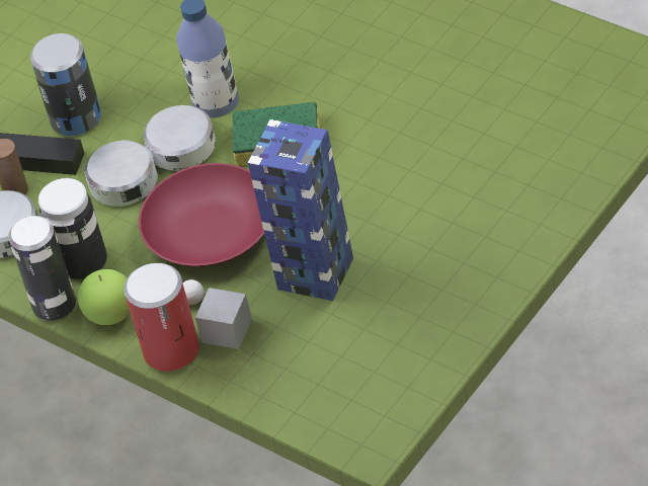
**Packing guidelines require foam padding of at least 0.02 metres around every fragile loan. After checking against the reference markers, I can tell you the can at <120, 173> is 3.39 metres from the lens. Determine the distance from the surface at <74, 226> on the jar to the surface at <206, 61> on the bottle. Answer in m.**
I get 0.29 metres.

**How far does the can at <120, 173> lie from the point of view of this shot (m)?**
It's 3.39 metres away.

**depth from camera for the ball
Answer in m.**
3.26 metres from the camera.

